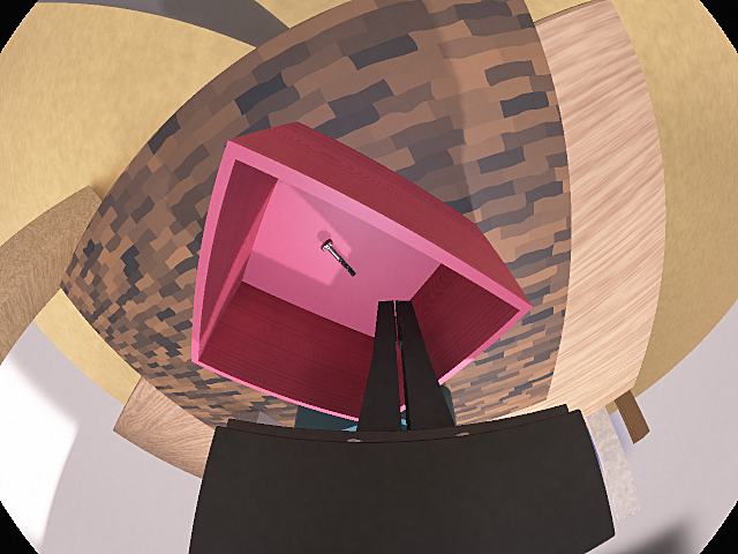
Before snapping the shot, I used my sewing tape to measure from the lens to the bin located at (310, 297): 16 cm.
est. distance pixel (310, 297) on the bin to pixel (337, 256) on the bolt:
4 cm
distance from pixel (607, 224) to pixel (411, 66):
16 cm
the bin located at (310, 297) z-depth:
16 cm
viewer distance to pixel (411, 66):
9 cm
